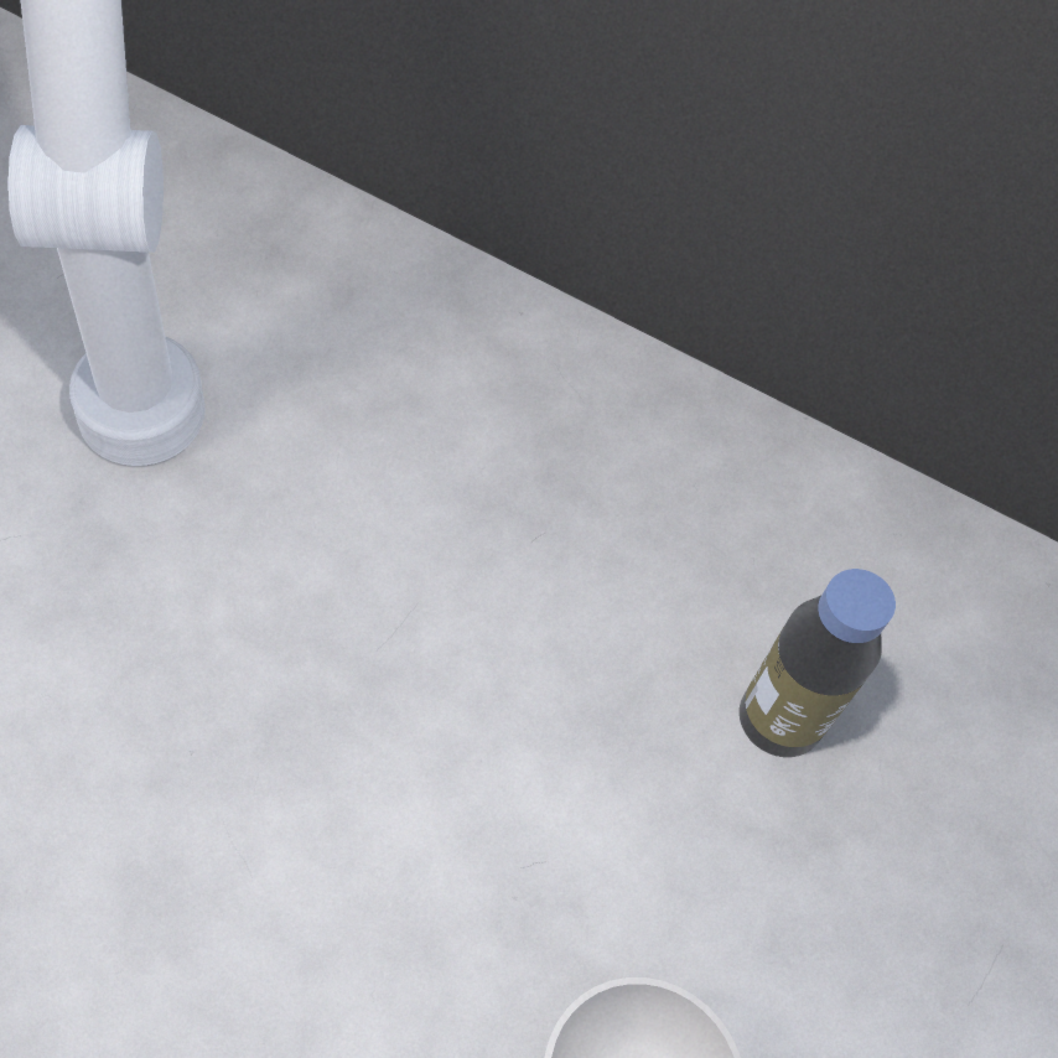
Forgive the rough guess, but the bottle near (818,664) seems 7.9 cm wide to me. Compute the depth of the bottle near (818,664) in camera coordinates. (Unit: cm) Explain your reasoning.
Actual size ~ 4.3 cm
Edge pixels: (780, 633), (858, 690)
Apparent size = sqrt((858 - 780)**2 + (690 - 633)**2) = 97 px
Focal length ~ 1470 px
Depth = focal length * actual size / apparent size = 1470 * 4.3 / 97 = 65.2 cm
